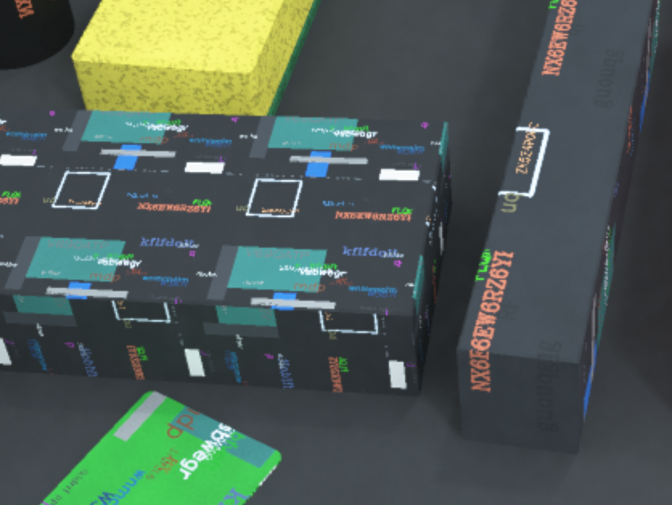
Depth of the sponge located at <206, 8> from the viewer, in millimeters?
The scene depth at the sponge located at <206, 8> is 610 millimeters.
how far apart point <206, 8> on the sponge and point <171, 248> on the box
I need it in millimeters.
In the real scene, point <206, 8> on the sponge and point <171, 248> on the box are separated by 130 millimeters, point to point.
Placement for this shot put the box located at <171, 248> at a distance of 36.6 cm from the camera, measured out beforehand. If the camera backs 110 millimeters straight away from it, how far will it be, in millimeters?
That would be 476 millimeters.
